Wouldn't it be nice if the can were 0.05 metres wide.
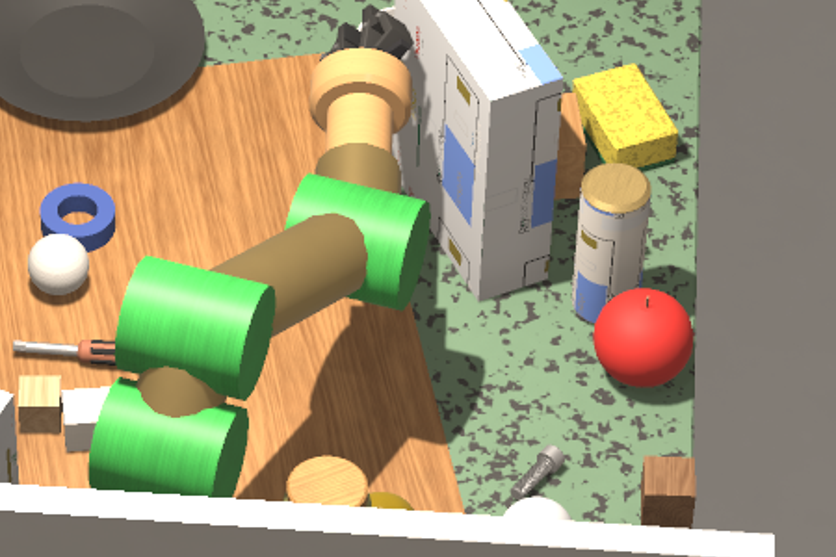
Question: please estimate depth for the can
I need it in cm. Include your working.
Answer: Actual size: about 5.2 cm
Endpoints: (576, 240), (644, 246)
Apparent size = sqrt((644 - 576)^2 + (246 - 240)^2) = 68 px
Focal length: about 4160 px
Distance = focal length * actual size / apparent size = 4160 * 5.2 / 68 = 318.1 cm
